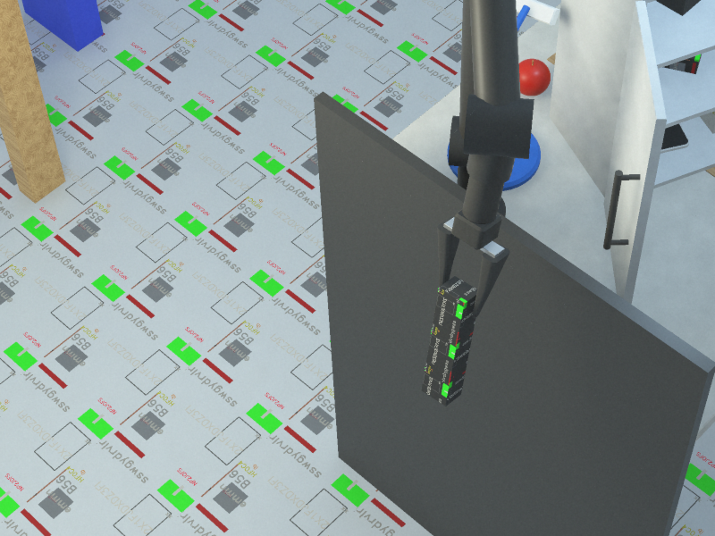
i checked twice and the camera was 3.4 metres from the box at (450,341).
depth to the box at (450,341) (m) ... 3.4
